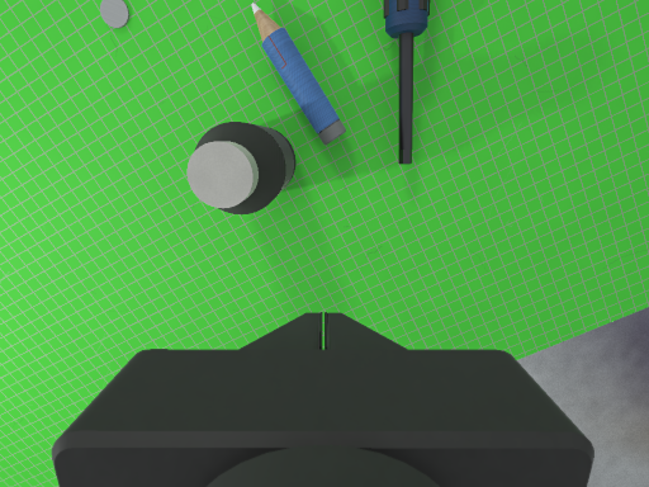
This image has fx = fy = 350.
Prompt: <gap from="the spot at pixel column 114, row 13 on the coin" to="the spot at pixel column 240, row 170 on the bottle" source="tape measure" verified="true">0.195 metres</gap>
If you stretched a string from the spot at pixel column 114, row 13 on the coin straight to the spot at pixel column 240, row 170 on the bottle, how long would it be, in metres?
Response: 0.195

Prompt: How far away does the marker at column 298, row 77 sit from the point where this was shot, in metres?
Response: 0.254

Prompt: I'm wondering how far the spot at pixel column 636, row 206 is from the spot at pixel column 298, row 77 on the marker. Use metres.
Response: 0.303

